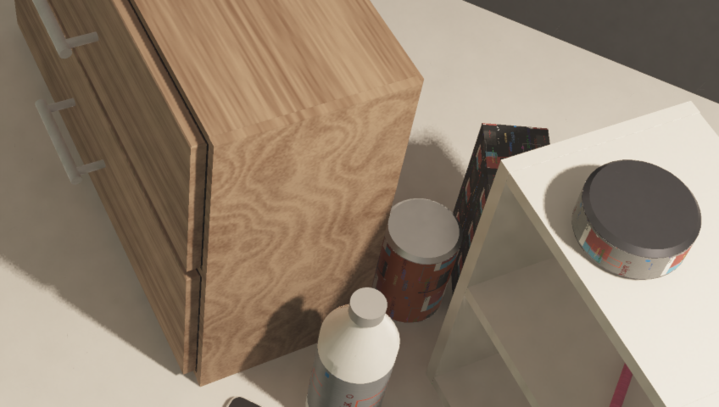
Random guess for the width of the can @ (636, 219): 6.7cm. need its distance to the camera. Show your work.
Physical span ≈ 8.2 cm
Endpoints: (583, 189), (689, 249)
Span in pixels = √((689 − 583)² + (249 − 189)²) = 122 px
Focal length ≈ 1220 px
Distance from the camera = focal length × physical span ÷ span in pixels = 1220 × 8.2 ÷ 122 = 82.0 cm
